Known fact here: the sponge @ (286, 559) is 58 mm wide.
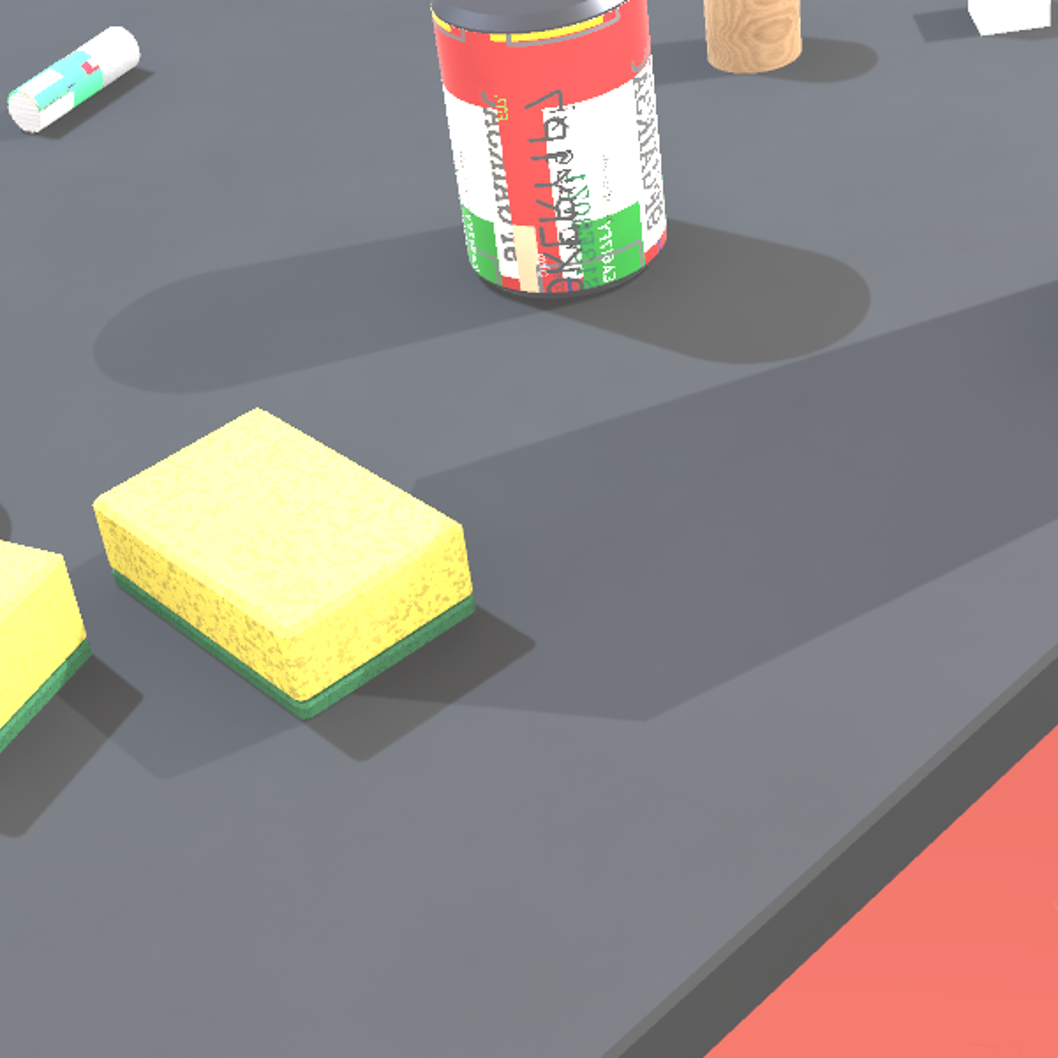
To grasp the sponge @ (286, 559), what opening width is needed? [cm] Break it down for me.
Physical size = 5.8 cm (from the question)
Answer: 5.8 cm
